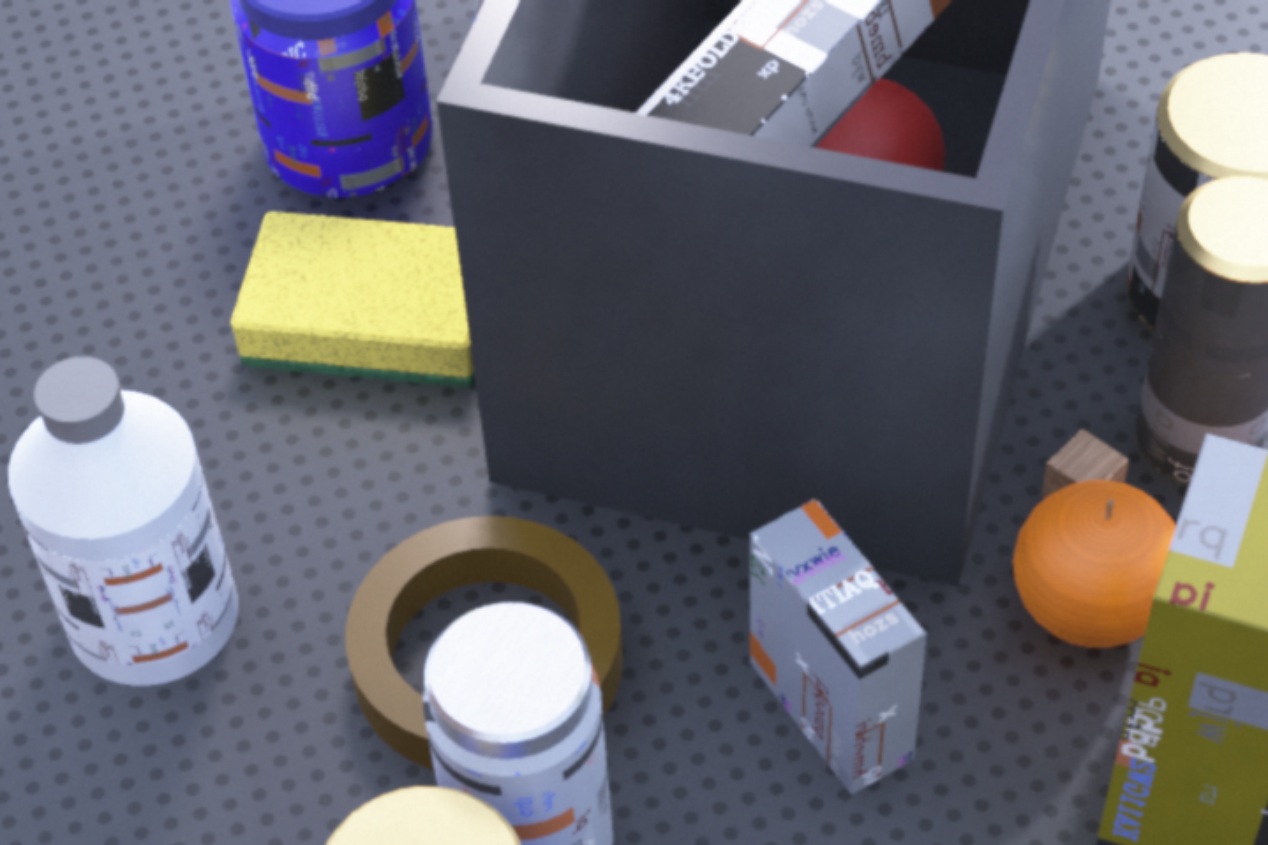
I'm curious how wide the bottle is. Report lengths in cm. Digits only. 6.7
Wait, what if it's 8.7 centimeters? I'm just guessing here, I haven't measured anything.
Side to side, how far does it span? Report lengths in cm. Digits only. 6.7
